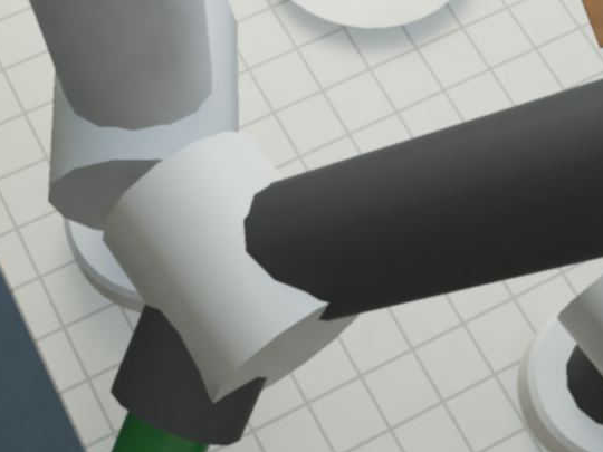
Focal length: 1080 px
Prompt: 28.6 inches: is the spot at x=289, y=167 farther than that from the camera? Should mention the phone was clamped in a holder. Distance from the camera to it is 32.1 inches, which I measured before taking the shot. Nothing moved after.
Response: yes

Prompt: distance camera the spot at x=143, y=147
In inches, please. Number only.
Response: 22

